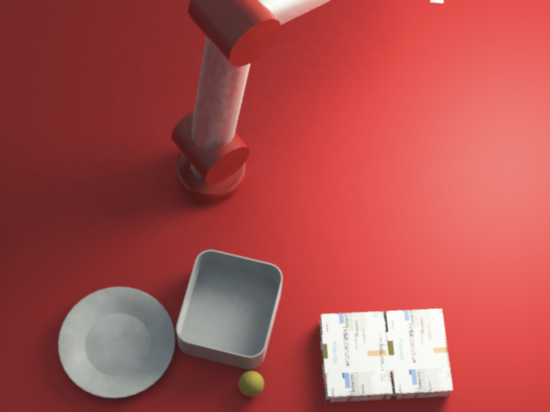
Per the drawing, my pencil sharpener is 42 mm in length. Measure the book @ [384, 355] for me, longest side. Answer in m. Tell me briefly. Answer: 0.22m, roughly.
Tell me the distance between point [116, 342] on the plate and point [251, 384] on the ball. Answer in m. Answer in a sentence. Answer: That's roughly 0.25m.
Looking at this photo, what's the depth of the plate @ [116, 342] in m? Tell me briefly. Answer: Around 1.83m.
